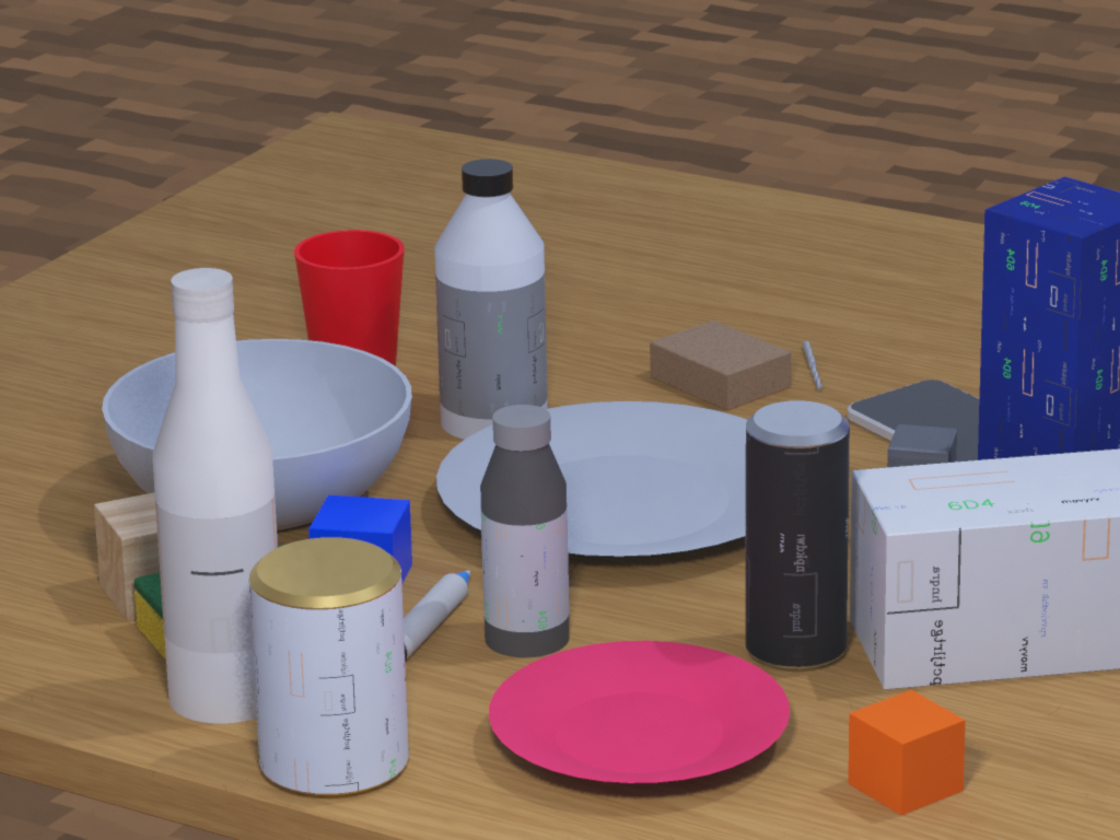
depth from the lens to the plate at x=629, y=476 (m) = 2.16
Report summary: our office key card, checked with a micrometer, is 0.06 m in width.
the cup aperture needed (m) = 0.06
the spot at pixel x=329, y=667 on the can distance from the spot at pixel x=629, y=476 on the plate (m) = 0.4
